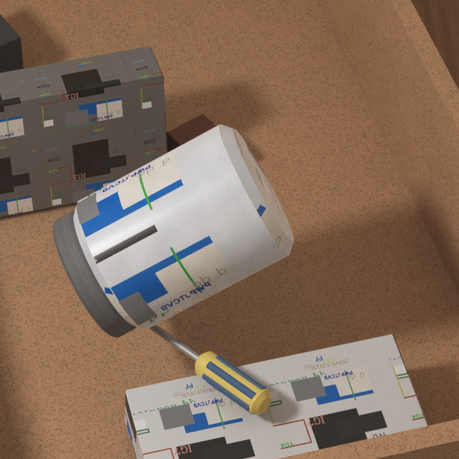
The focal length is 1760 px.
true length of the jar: 13.6 centimetres.
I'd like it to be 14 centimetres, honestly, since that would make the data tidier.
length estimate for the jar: 13.6 centimetres.
